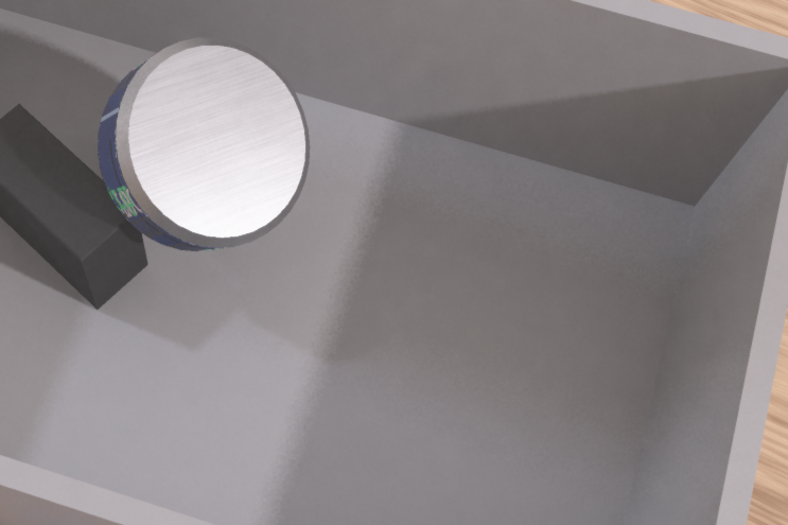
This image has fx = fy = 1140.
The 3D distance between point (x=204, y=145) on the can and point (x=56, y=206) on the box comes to 7.2 centimetres.
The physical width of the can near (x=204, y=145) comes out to 8.8 centimetres.
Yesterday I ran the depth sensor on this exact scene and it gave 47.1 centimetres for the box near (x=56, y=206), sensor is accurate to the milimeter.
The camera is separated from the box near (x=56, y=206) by 47.1 centimetres.
